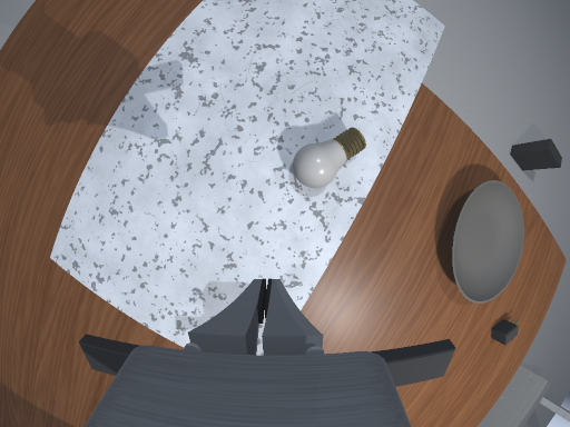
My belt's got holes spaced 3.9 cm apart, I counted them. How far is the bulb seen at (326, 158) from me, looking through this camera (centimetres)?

23.2 cm

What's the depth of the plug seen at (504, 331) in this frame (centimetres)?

30.1 cm

